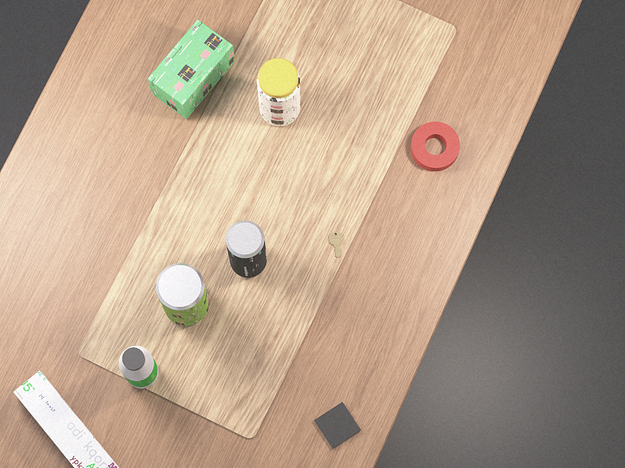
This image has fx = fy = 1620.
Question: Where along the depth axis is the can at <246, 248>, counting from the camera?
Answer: 2.2 m

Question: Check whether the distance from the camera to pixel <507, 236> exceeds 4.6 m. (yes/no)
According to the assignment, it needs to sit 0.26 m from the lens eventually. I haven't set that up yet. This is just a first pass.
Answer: No

